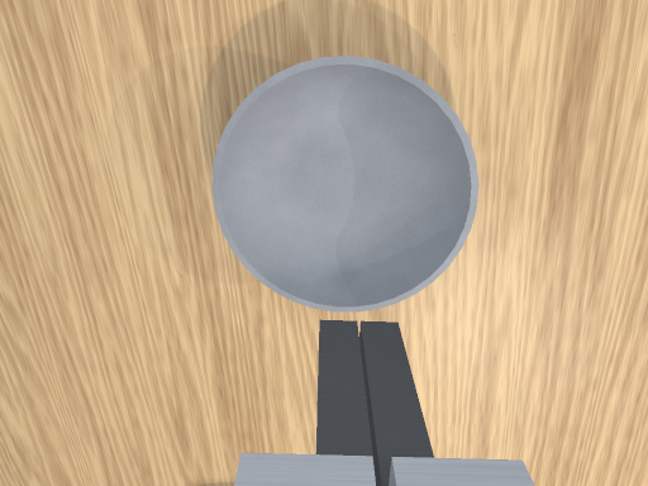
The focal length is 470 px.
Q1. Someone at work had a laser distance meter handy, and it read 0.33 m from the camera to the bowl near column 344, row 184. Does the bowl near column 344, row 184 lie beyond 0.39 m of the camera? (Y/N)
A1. N

